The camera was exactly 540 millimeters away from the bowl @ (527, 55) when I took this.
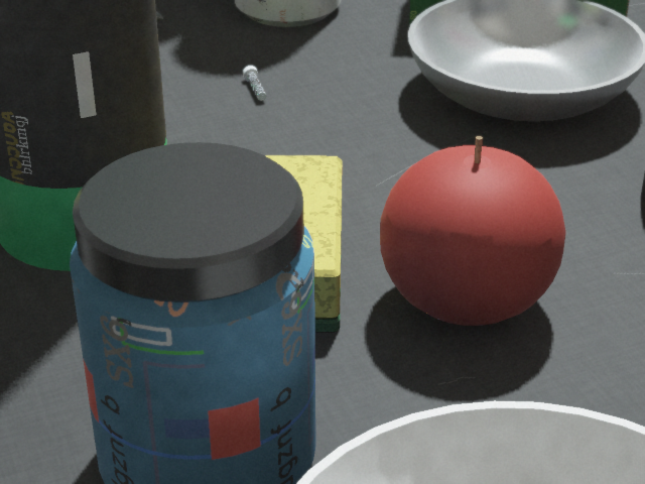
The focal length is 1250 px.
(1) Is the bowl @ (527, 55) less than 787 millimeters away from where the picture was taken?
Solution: Yes
